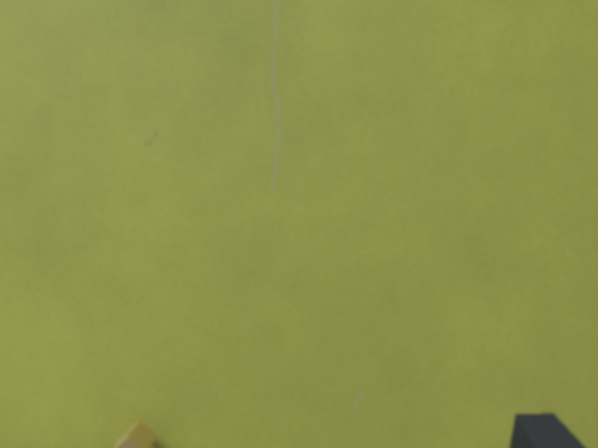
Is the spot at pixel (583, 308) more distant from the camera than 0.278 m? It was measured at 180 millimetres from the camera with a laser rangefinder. No
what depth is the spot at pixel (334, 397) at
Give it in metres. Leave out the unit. 0.18
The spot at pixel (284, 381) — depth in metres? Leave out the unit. 0.18
